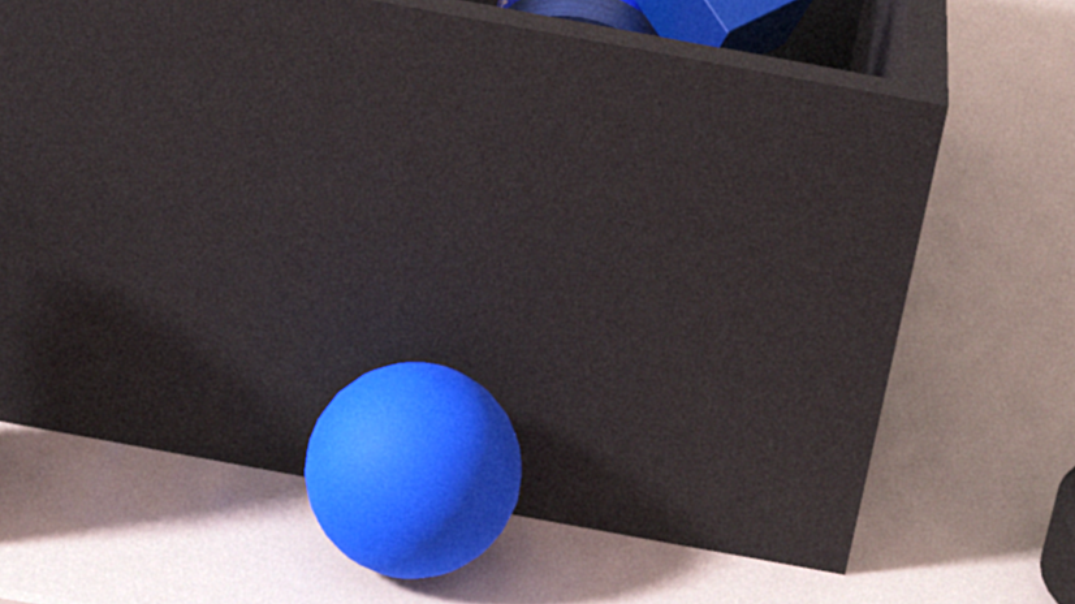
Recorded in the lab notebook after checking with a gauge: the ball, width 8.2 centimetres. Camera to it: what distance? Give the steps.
True span = 8.2 cm, as given
Opposite edges: (337, 547), (490, 394)
Span in pixels = sqrt((490 - 337)^2 + (547 - 394)^2) = 216 px
Focal length ≈ 2760 px
Distance = focal length * true span / span in pixels = 2760 * 8.2 / 216 = 104.8 cm
